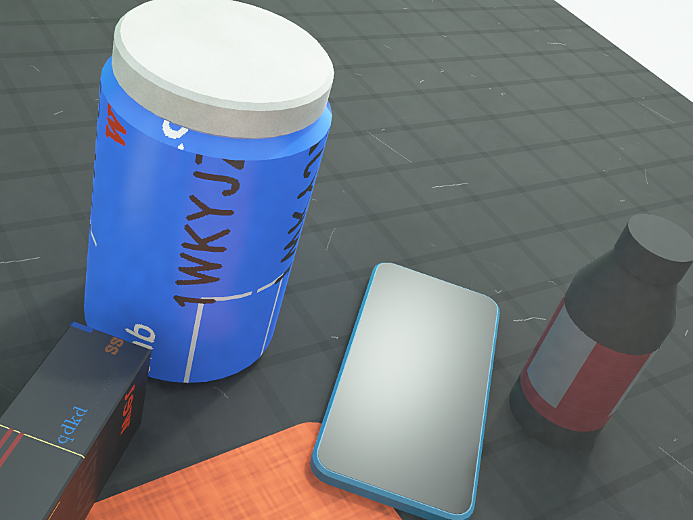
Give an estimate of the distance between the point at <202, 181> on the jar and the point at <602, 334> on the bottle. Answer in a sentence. Measured in 3D, the distance from the point at <202, 181> on the jar to the point at <602, 334> on the bottle is 17.7 centimeters.
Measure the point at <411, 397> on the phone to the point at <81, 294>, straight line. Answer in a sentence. Measured point to point, the point at <411, 397> on the phone and the point at <81, 294> are 16.1 centimeters apart.
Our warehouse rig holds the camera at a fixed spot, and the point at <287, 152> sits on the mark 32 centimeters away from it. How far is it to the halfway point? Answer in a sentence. That comes to 16 centimeters.
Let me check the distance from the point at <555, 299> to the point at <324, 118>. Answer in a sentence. Measured point to point, the point at <555, 299> and the point at <324, 118> are 22.9 centimeters apart.
